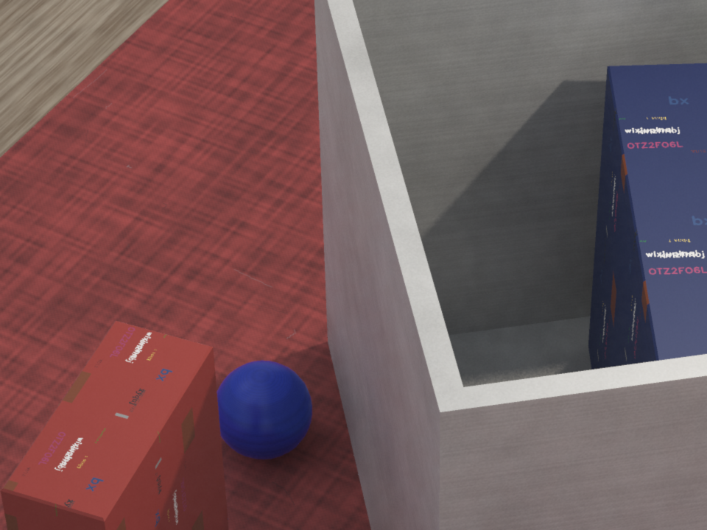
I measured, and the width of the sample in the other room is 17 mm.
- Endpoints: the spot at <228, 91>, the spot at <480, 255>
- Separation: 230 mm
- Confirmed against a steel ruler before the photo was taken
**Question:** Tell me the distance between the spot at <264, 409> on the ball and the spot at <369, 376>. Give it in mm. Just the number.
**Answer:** 86

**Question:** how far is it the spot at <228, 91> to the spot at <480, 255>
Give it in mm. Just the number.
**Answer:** 230

